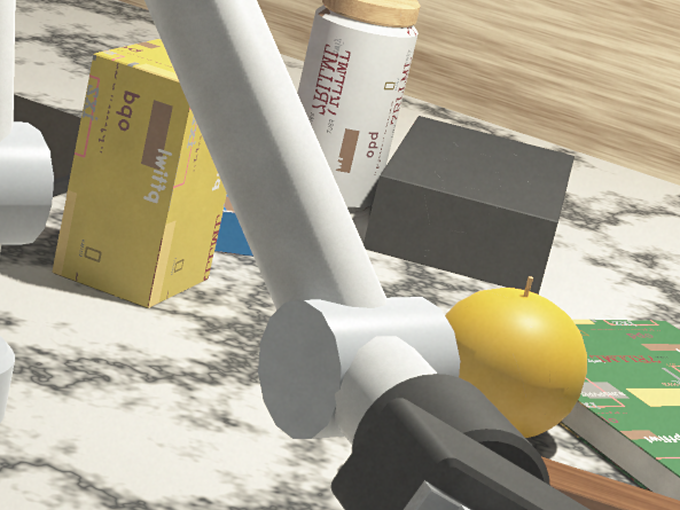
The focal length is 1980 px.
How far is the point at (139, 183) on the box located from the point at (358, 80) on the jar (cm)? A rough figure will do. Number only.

27

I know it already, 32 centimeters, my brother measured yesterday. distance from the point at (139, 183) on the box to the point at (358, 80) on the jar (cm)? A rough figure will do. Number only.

32

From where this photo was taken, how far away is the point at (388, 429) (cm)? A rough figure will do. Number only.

74

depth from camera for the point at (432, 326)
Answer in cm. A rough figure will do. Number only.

91

